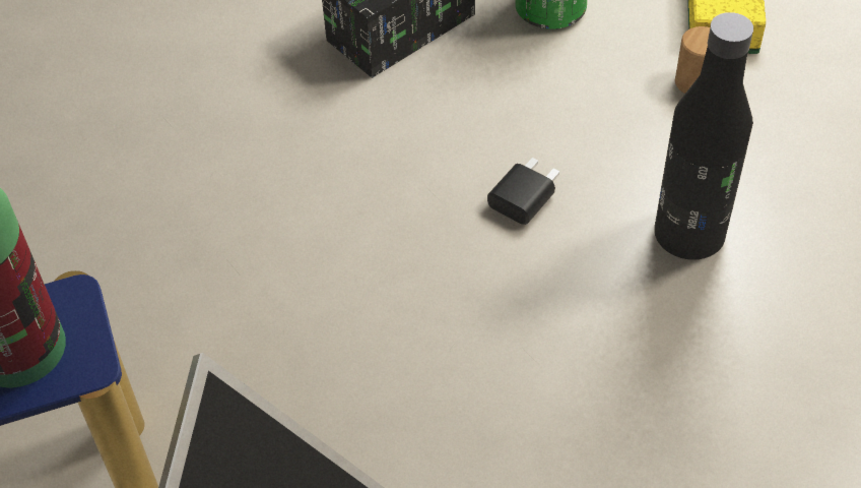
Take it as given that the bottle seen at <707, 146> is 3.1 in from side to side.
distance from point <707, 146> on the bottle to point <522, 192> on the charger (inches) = 9.8
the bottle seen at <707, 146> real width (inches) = 3.1
